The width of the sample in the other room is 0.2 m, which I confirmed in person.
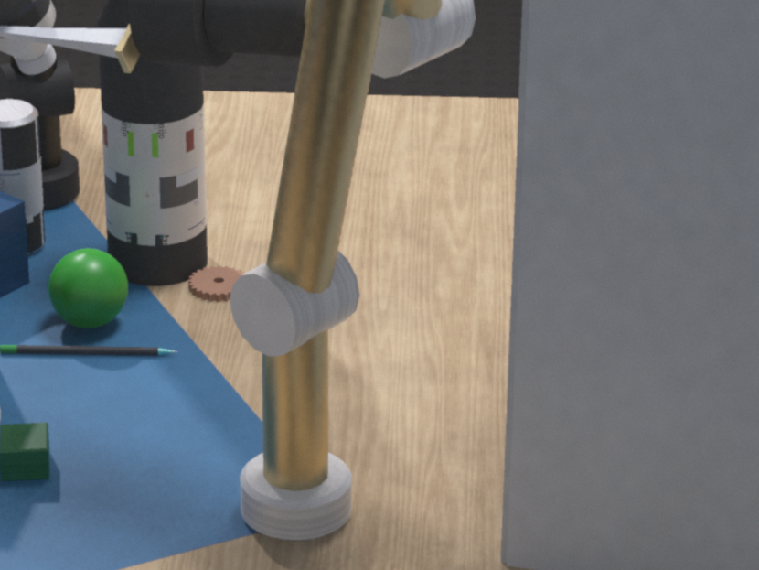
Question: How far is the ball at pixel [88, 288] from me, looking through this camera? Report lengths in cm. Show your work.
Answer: Actual size: about 6.5 cm
Opposite edges: (60, 316), (115, 260)
Size in pixels = sqrt((115 - 60)^2 + (316 - 260)^2) = 78 px
Focal length: about 2540 px
Depth = focal length * actual size / size in pixels = 2540 * 6.5 / 78 = 211.7 cm
